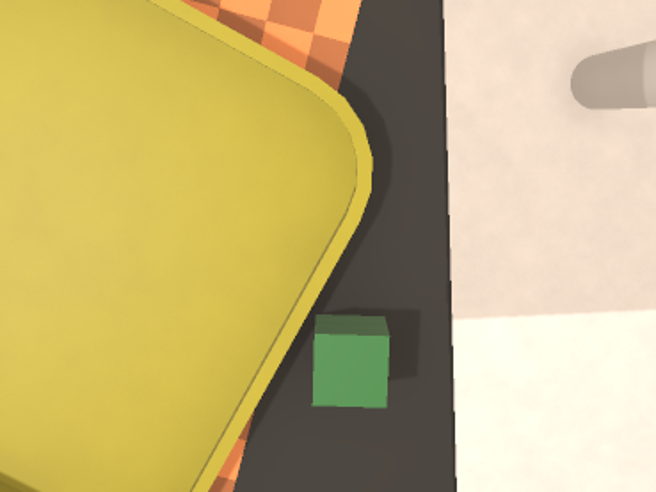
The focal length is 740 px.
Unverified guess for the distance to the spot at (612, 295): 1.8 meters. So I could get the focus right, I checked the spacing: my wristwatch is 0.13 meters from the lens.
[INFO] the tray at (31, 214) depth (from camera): 0.323 meters
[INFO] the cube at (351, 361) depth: 0.304 meters
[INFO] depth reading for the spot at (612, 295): 1.297 meters
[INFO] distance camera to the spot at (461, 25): 1.222 meters
